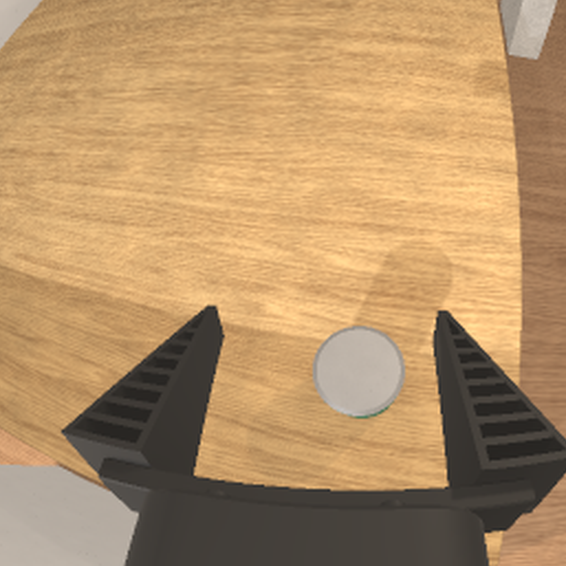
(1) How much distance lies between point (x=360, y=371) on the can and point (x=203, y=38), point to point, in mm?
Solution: Roughly 657 mm.
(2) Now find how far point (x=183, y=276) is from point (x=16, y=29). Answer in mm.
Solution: Roughly 1038 mm.
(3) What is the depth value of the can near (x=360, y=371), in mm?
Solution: Roughly 324 mm.
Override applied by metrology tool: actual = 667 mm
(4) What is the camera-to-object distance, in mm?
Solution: 667 mm.
